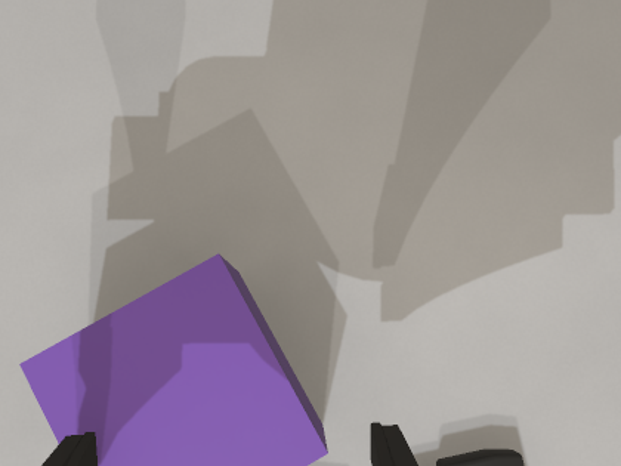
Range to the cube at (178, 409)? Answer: 5.2 inches
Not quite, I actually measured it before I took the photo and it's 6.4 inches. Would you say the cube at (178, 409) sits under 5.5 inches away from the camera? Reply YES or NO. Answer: NO
